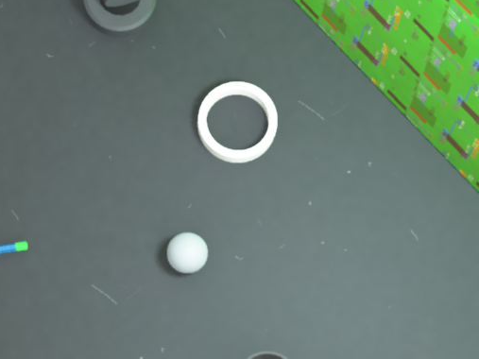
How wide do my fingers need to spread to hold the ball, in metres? About 0.05 meters
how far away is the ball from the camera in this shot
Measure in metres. About 3.87 meters
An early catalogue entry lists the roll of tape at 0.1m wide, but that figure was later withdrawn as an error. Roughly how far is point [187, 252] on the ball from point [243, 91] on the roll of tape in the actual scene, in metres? About 0.22 meters
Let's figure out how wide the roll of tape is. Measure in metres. About 0.09 meters
